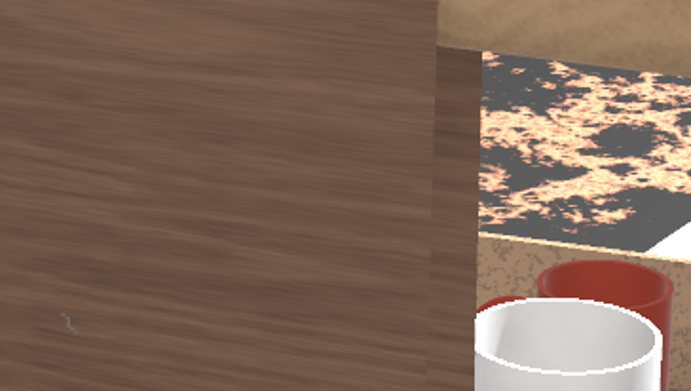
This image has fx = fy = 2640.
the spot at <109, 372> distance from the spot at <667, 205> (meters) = 1.054
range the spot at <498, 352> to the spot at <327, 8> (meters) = 0.66
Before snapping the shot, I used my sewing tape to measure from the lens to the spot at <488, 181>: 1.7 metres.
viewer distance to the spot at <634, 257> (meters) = 1.371
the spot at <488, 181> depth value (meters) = 1.7
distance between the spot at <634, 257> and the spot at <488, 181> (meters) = 0.337
